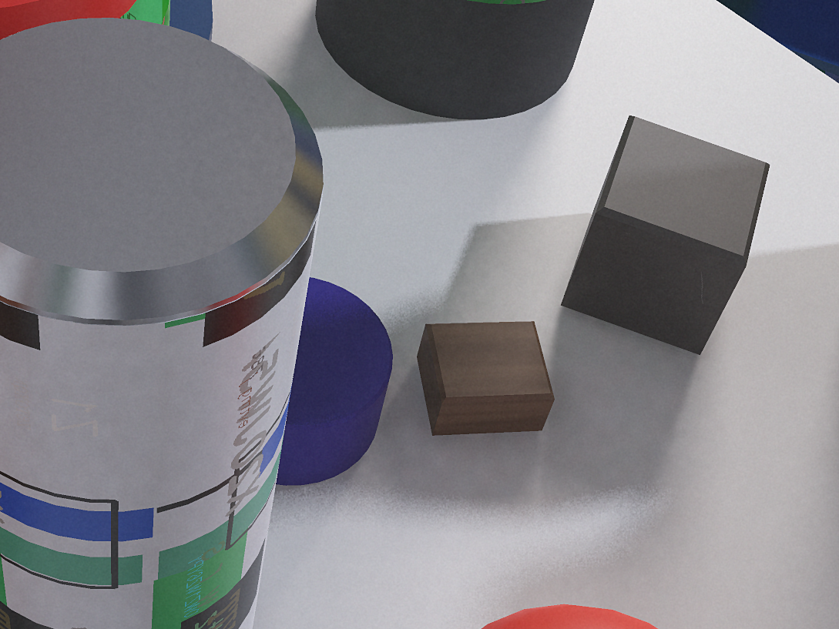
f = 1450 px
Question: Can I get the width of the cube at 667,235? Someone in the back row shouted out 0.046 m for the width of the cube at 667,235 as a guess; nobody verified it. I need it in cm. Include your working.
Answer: Depth ≈ 33.1 cm
Opposite edges: (594, 209), (746, 263)
Size in pixels = sqrt((746 - 594)^2 + (263 - 209)^2) = 161 px
Actual size = depth * size in pixels / focal length = 33.1 * 161 / 1450 = 3.7 cm
